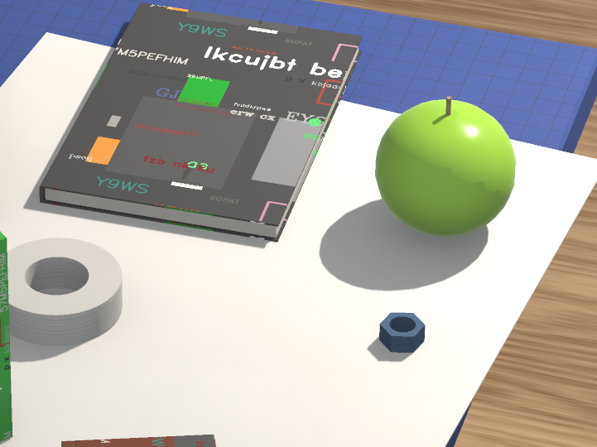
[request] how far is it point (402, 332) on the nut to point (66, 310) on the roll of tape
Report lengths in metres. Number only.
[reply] 0.16
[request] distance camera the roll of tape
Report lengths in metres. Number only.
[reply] 1.78
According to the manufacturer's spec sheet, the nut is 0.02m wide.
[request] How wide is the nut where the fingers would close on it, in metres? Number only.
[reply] 0.02
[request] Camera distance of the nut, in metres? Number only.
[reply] 1.63
